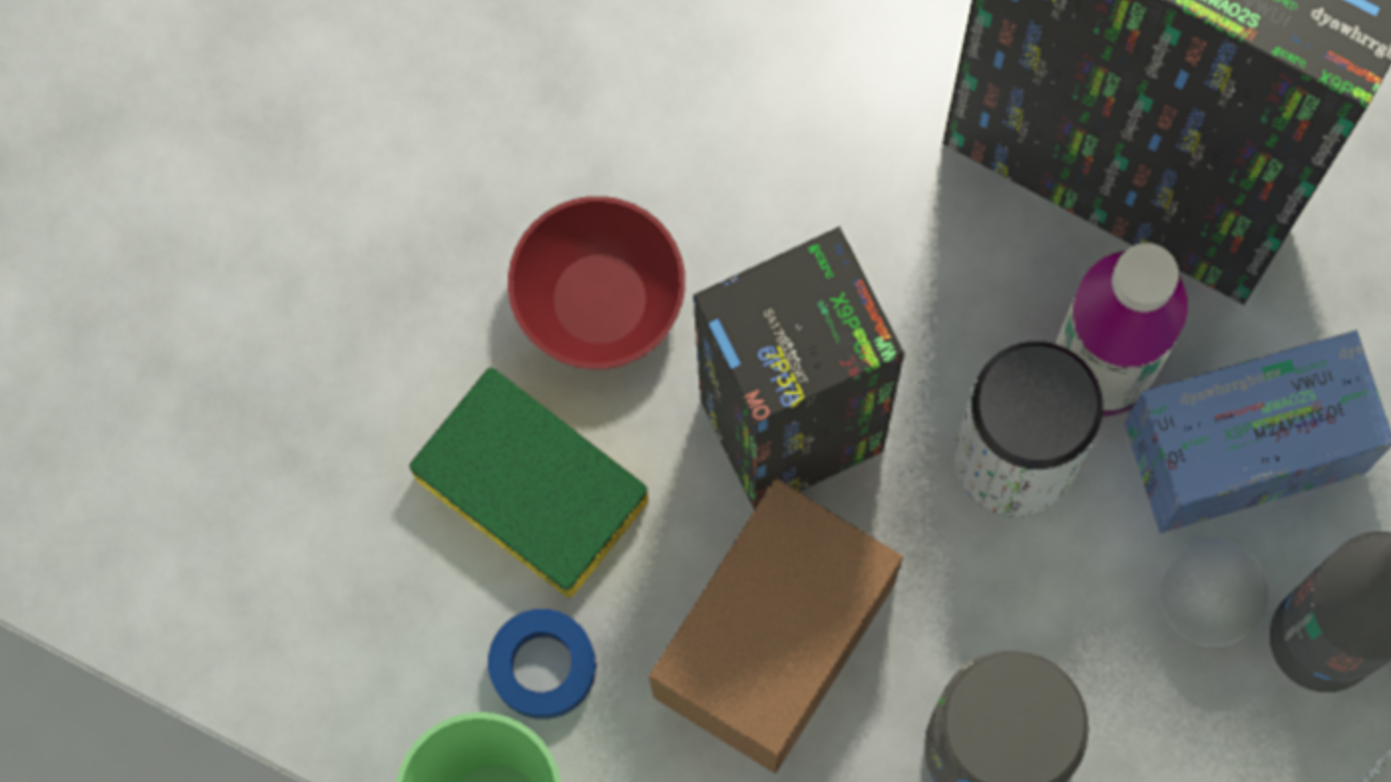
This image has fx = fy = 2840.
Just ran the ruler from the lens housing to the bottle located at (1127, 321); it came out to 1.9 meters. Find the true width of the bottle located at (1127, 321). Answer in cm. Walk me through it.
Distance = 190.0 cm, as given
Edges: (1073, 299), (1170, 351)
Size in the image = sqrt((1170 - 1073)^2 + (351 - 299)^2) = 110 px
Physical size = distance * size in the image / focal length = 190.0 * 110 / 2840 = 7.4 cm
